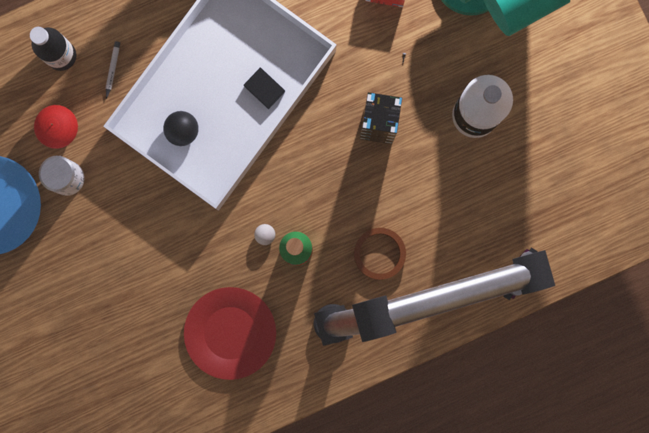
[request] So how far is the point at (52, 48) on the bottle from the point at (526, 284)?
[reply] approximately 0.96 m
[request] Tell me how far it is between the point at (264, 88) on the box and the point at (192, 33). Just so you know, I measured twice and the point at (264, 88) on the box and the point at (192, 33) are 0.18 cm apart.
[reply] 0.18 cm can't be right. It looks like about 0.18 m.
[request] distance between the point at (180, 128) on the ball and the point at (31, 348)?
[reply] approximately 0.51 m
